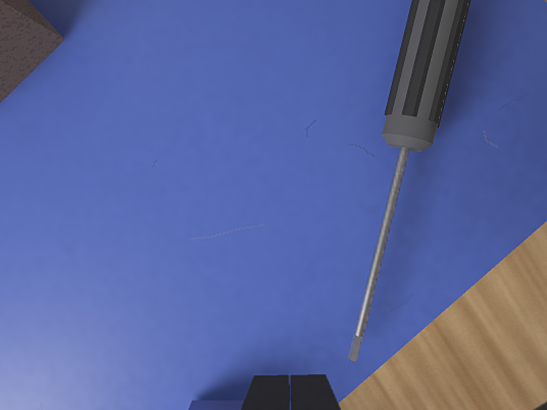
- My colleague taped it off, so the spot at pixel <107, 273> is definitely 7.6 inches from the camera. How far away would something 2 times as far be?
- 15.2 inches
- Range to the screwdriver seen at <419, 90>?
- 6.4 inches
